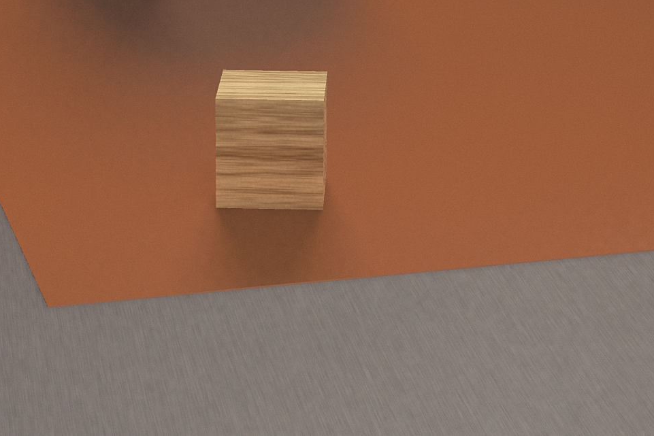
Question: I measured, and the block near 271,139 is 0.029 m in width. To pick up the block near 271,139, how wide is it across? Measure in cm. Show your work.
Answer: True size ~ 2.9 cm (from the question)
Answer: 2.9 cm
